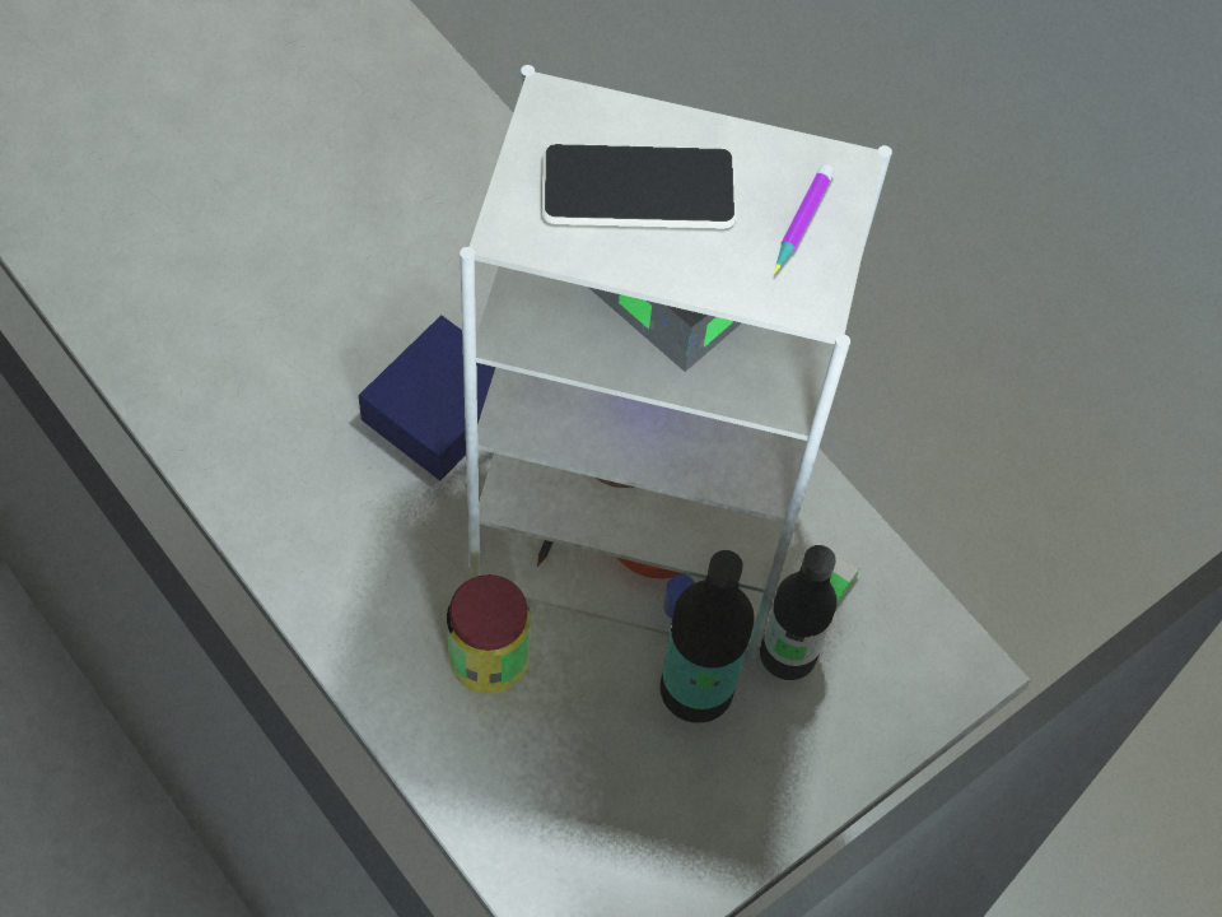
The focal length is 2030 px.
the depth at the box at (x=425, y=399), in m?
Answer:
Looks like 2.15 meters.
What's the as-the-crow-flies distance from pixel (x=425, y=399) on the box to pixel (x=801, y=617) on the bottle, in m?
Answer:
It comes to 0.48 meters.
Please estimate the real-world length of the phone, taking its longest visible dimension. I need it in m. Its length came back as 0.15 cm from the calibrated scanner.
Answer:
It looks closer to 0.15 meters, so I'd double-check that 0.15 cm.
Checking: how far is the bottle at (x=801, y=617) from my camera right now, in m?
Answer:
I'd say 1.95 meters.
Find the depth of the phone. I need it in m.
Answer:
It's roughly 1.58 meters from the lens.
